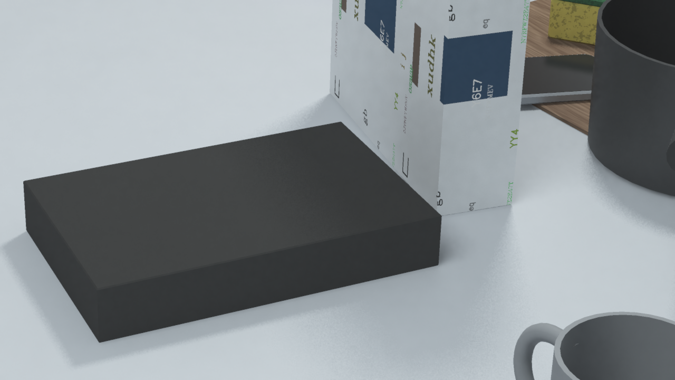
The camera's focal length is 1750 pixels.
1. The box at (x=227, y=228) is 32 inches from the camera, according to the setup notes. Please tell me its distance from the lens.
32 inches
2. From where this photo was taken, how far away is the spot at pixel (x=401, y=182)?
33.8 inches
